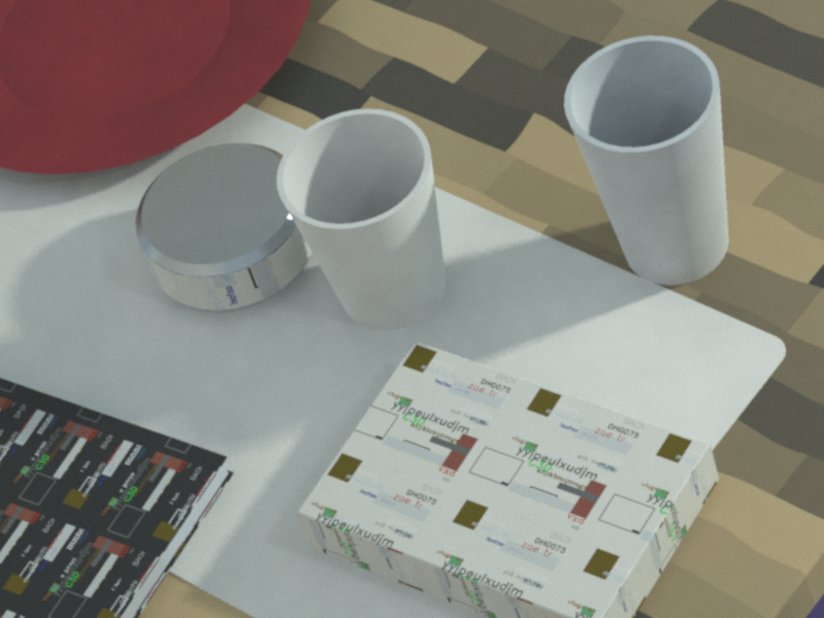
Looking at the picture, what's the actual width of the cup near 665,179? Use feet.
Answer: 0.2 ft
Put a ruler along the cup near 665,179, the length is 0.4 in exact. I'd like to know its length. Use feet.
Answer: About 0.4 ft, going by the photo. Is 0.4 in a typo?
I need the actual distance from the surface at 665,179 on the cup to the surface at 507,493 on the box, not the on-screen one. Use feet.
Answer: 0.5 ft
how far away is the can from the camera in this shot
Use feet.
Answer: 5.3 ft
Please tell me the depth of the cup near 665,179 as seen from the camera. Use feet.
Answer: 5 ft
